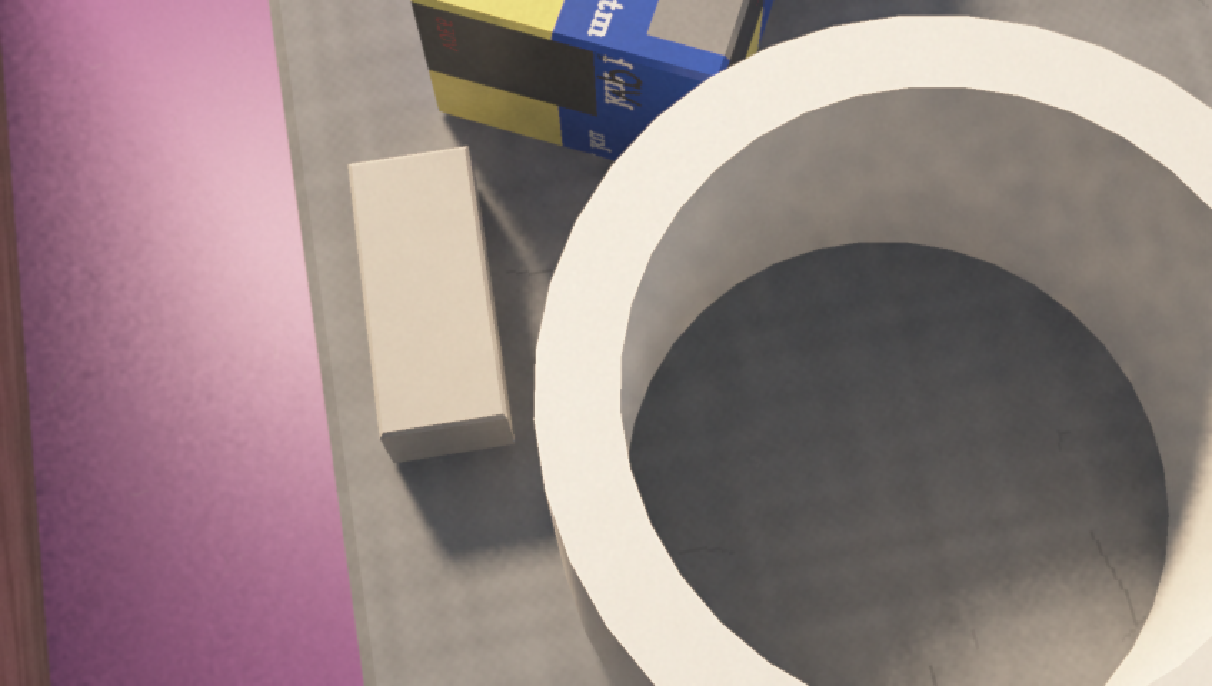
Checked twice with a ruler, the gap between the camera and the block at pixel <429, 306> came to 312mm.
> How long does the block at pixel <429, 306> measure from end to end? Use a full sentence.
The overall length of the block at pixel <429, 306> works out to 59mm.
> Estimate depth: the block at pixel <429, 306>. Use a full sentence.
The distance from the camera to the block at pixel <429, 306> is 312mm.
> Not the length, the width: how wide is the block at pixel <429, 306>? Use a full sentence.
The block at pixel <429, 306> has a width of 24mm.
